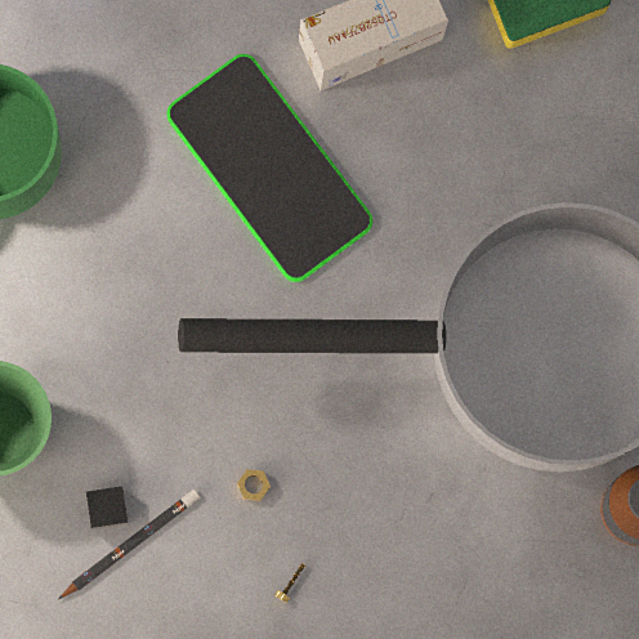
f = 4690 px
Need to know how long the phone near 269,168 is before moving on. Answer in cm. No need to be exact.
The longest visible dimension of the phone near 269,168 is 15cm.

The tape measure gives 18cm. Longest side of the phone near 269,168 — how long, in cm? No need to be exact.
Along its longest axis, the phone near 269,168 measures 18cm.

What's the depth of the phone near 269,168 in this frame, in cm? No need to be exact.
Seen from the camera, the phone near 269,168 lies at a depth of 381cm.

